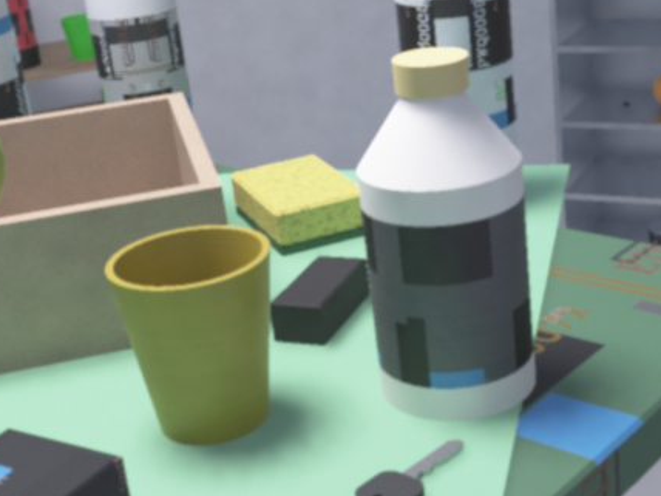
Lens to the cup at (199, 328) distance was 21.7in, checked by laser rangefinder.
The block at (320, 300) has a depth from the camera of 26.1in.
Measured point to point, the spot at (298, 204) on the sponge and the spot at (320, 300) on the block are 5.6in apart.
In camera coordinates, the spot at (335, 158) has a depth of 141.5in.
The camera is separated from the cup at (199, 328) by 21.7in.
